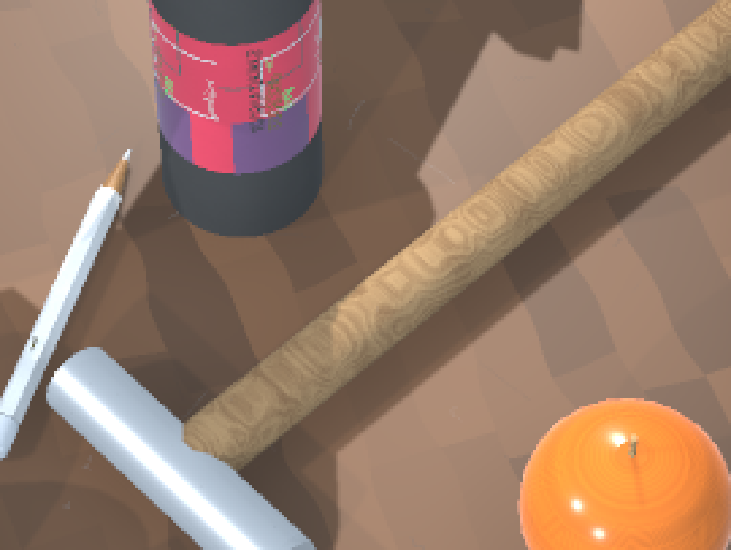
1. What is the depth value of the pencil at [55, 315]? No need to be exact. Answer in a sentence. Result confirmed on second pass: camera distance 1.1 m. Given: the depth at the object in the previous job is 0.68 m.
The depth is 1.1 m.
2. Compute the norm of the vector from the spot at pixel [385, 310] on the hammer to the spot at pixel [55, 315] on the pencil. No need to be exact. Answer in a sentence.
It comes to 0.1 m.
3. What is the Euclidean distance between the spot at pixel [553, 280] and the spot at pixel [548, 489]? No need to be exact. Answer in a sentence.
It comes to 0.1 m.
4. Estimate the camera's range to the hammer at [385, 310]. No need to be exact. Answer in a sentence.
The depth is 1.1 m.
